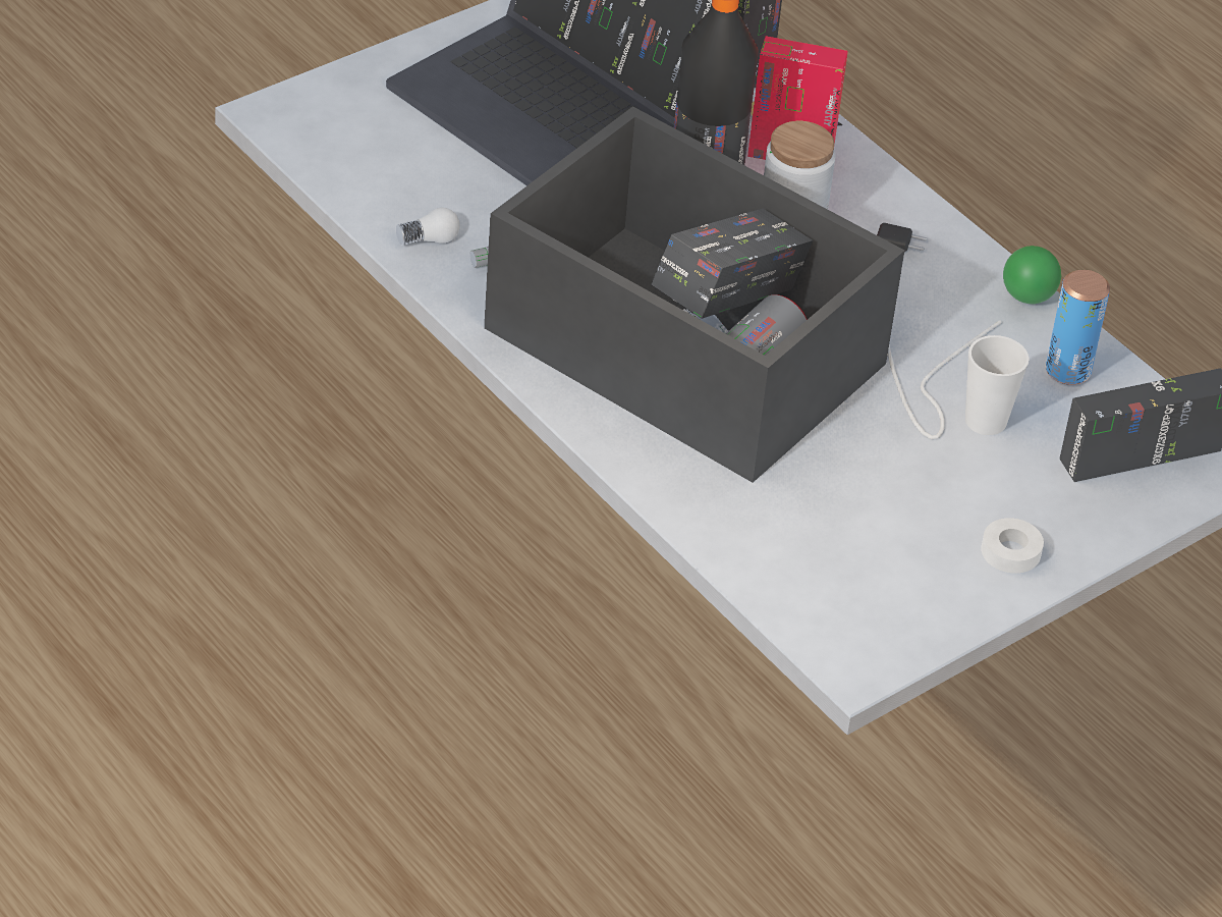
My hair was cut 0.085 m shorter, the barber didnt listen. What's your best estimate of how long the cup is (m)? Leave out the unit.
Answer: 0.11
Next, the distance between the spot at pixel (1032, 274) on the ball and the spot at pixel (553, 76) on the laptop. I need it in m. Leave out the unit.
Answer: 0.68
